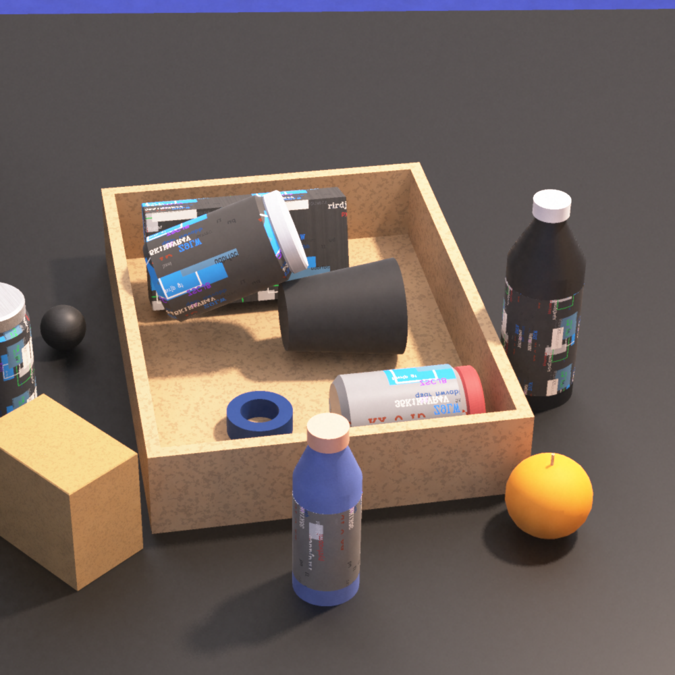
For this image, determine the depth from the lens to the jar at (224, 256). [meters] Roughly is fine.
1.6 m.
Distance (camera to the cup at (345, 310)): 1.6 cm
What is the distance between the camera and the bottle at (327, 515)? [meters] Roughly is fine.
1.3 m.
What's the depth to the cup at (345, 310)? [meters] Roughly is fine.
That 1.6 cm doesn't fit this picture. I'd estimate 1.6 m.
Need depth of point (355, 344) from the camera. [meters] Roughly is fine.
1.6 m.
